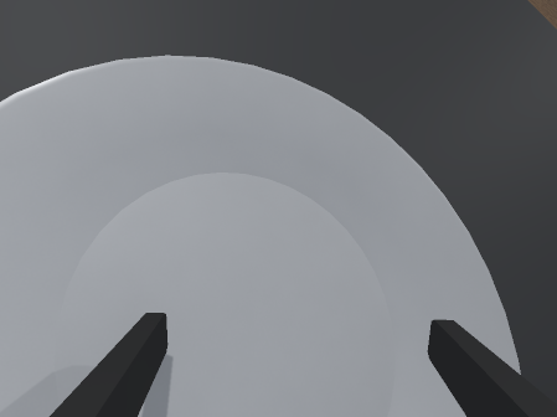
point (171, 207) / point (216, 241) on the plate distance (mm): 24
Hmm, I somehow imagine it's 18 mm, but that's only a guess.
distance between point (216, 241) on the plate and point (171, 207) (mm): 24
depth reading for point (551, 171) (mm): 299
